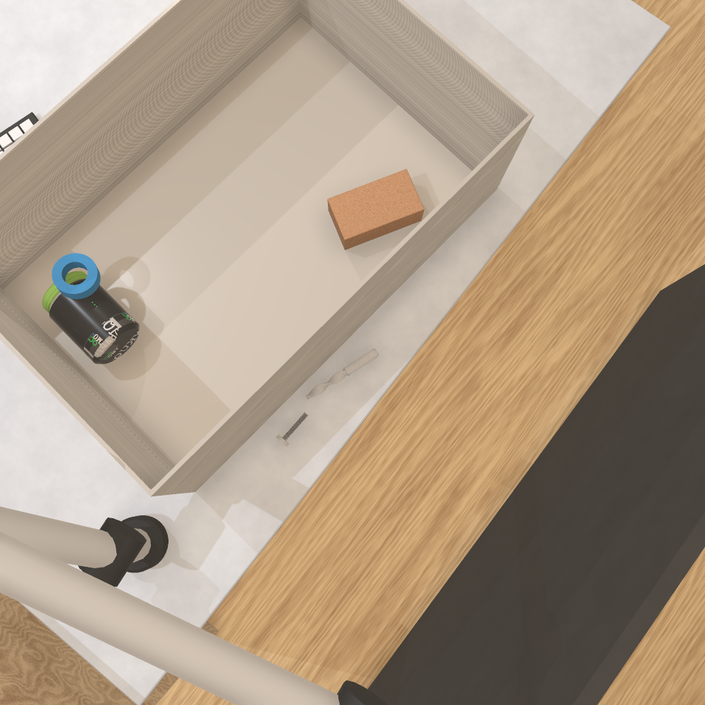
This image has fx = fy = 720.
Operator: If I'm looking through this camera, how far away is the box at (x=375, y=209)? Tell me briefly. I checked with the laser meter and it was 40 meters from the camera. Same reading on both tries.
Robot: That 40 meters doesn't fit this picture. I'd estimate 0.985 meters.
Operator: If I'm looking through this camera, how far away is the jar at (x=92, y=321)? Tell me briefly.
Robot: Roughly 0.926 meters from the viewpoint.
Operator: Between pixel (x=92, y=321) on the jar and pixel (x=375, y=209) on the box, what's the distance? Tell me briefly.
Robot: Just about 0.401 meters.
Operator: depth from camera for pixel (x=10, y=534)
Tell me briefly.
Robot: Somewhere near 0.675 meters.
